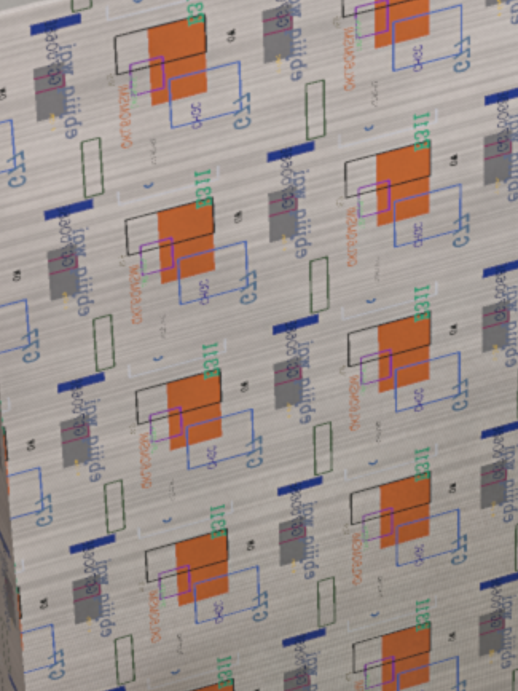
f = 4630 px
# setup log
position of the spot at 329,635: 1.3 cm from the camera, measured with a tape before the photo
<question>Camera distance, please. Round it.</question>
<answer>It looks closer to 1.26 metres, so I'd double-check that 1.3 cm.</answer>
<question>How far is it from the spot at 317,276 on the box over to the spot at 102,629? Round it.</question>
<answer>0.12 metres.</answer>
